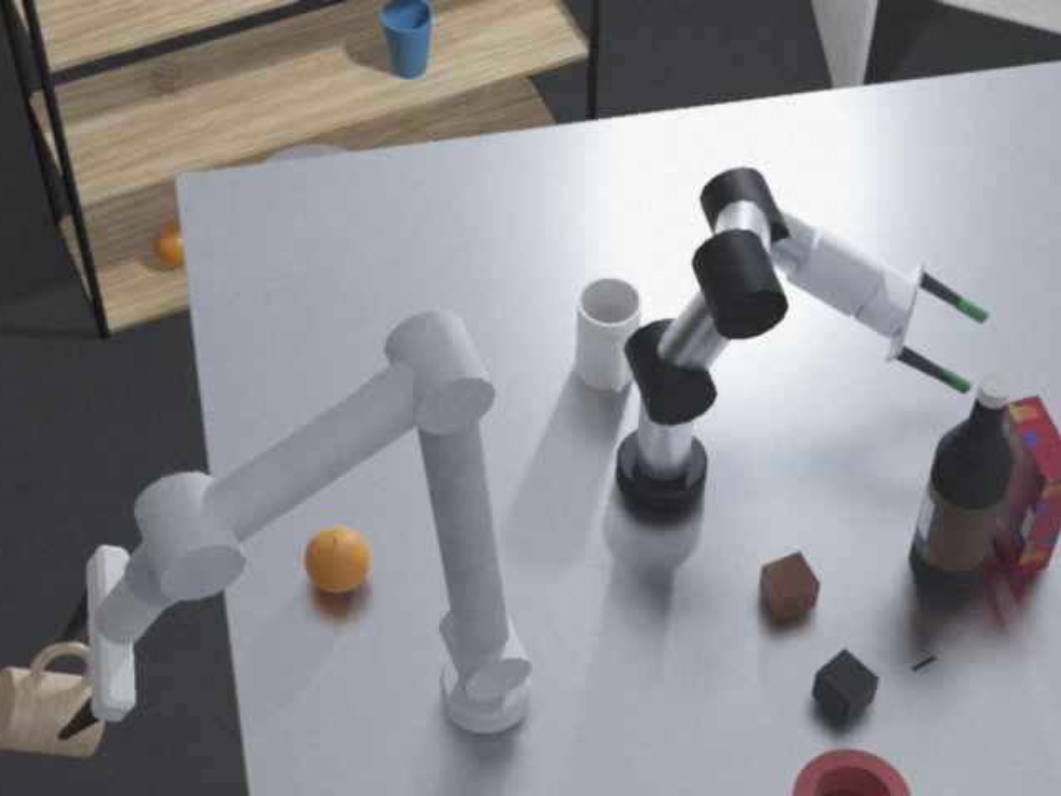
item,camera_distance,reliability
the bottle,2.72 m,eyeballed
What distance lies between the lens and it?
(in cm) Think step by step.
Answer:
Actual span ≈ 7.2 cm
Edge pixels: (931, 471), (1004, 492)
Apparent span = √((1004 − 931)² + (492 − 471)²) = 76 px
Focal length ≈ 2230 px
Depth = focal length × actual span / apparent span = 2230 × 7.2 / 76 = 211.3 cm
